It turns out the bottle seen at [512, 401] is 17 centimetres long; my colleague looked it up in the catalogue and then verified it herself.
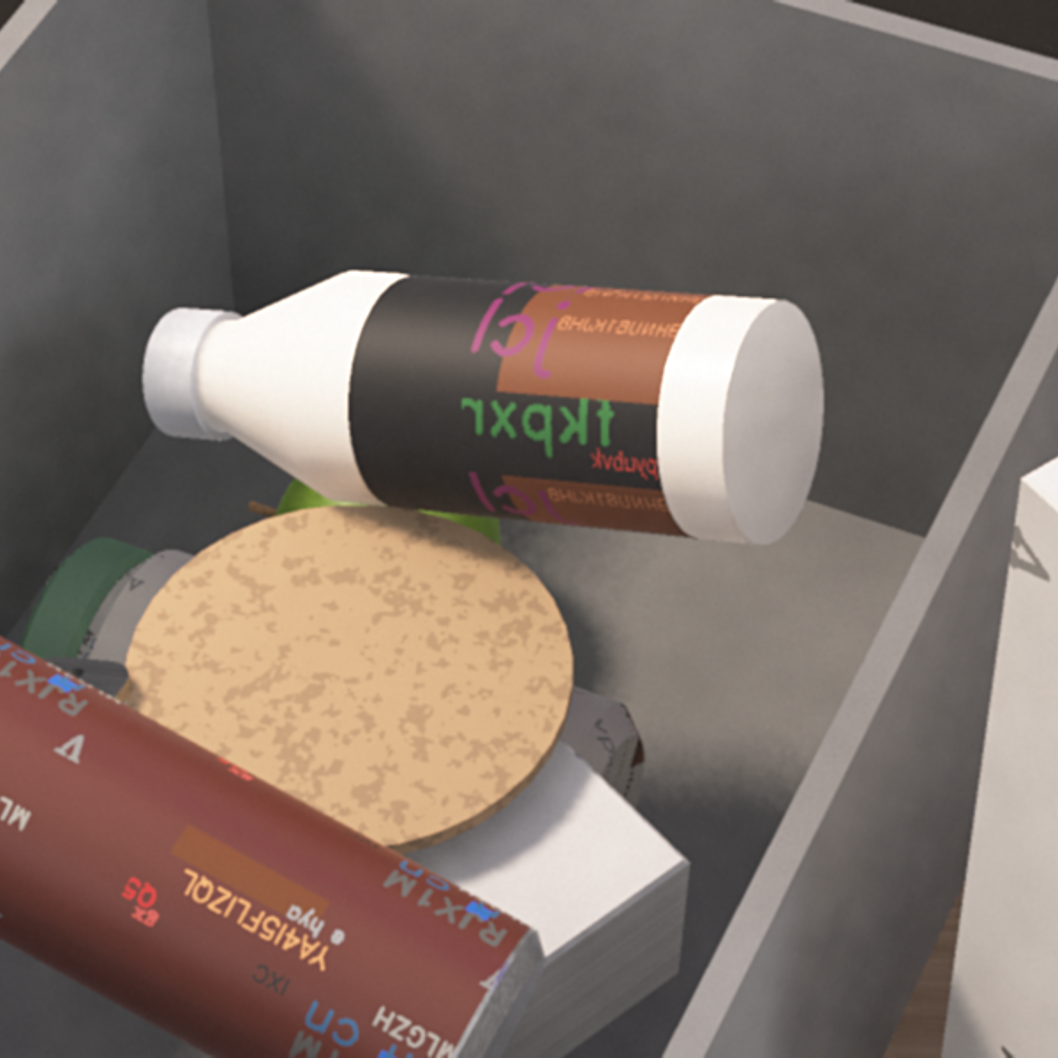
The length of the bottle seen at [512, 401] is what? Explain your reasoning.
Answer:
True size ≈ 17.0 cm (your figure)
No estimate is needed, so the answer is 17.0 cm.
